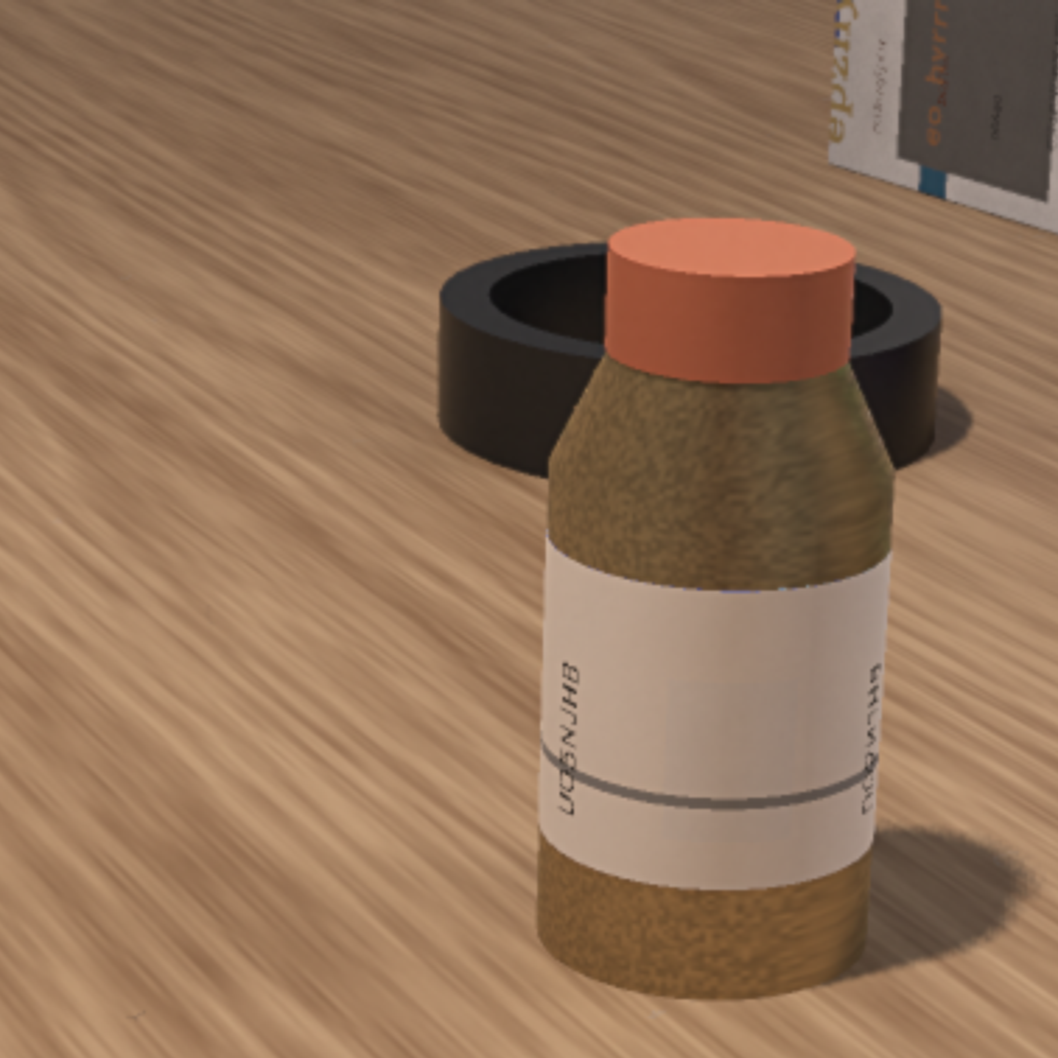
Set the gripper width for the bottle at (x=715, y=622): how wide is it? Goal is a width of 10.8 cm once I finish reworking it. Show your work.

Depth: about 45.1 cm
Endpoints: (543, 601), (885, 616)
Span in the image = sqrt((885 - 543)^2 + (616 - 601)^2) = 342 px
Focal length: about 3660 px
True span = depth * span in the image / focal length = 45.1 * 342 / 3660 = 4.2 cm
